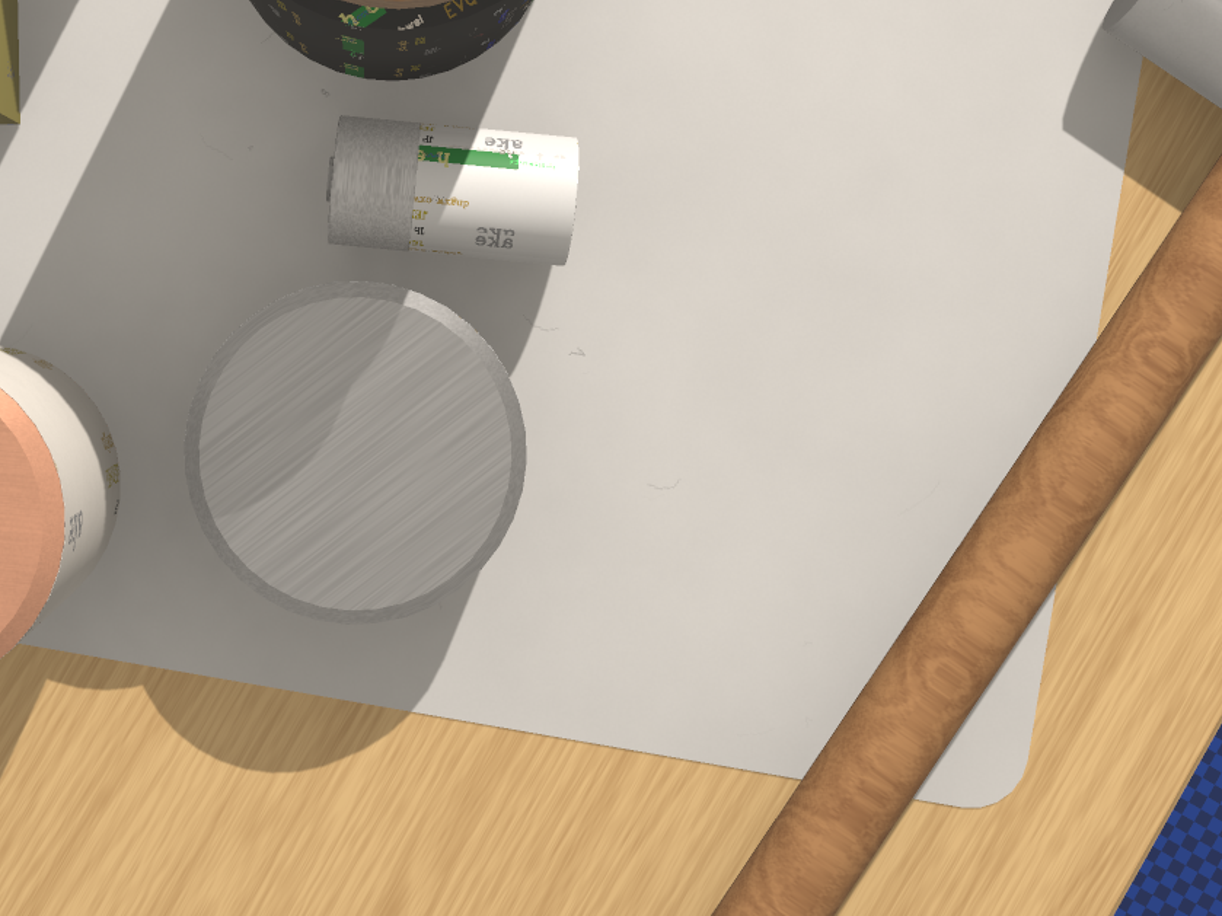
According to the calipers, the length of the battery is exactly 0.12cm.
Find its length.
I think there's been a mix-up: it looks like 6.1cm, not 0.12cm.
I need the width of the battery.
Approximately 3.2cm
